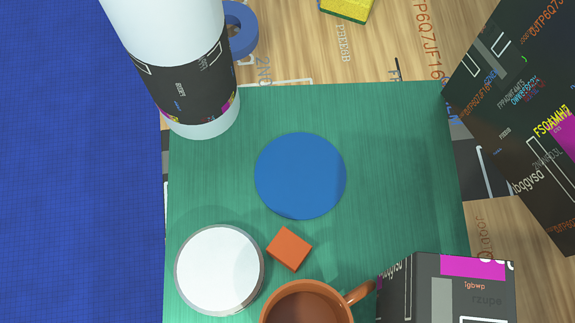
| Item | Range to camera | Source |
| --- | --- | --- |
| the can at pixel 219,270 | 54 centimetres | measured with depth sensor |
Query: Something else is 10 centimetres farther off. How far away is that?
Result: That would be 64 centimetres.
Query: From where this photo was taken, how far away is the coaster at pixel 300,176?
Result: It's 62 centimetres away.
